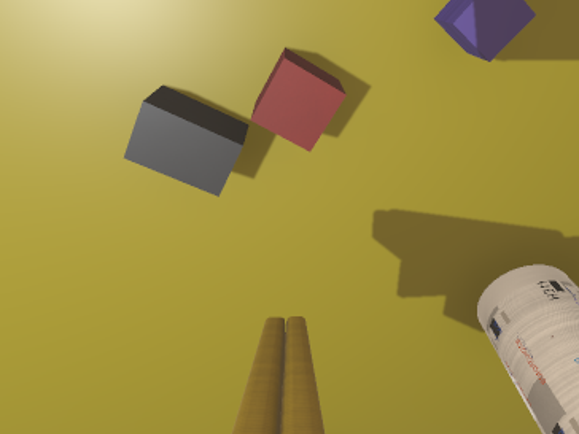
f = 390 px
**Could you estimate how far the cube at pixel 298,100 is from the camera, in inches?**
around 6.3 in

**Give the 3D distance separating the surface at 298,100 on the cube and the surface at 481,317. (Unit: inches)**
around 7.7 in

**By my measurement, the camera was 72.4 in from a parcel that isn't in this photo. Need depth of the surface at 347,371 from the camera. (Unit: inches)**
around 11.7 in

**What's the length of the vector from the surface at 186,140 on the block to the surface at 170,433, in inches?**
around 10.4 in

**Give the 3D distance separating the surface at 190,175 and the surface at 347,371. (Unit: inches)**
around 7.7 in

